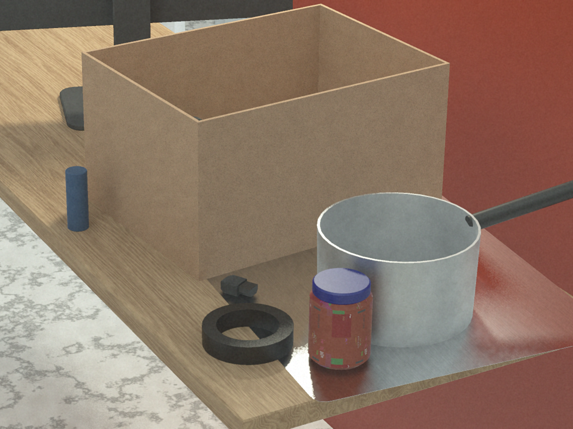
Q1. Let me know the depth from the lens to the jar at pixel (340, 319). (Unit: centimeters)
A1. Around 197 cm.

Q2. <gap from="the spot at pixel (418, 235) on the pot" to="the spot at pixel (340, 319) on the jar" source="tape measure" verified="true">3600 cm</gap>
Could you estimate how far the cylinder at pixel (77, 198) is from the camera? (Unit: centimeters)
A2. It's 230 cm away.

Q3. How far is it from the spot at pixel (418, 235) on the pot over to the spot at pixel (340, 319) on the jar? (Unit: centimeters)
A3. About 27 cm, going by the photo. Is 3600 cm a typo?

